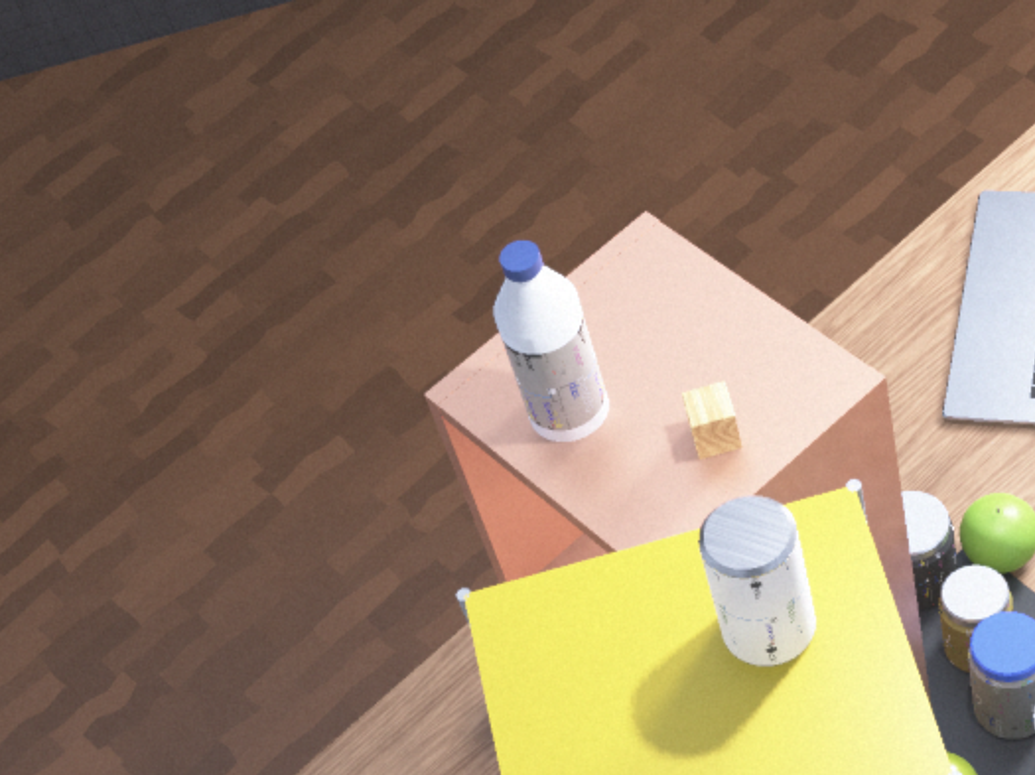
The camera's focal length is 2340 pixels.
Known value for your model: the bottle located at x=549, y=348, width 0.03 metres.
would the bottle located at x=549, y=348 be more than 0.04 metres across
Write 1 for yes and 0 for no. 0
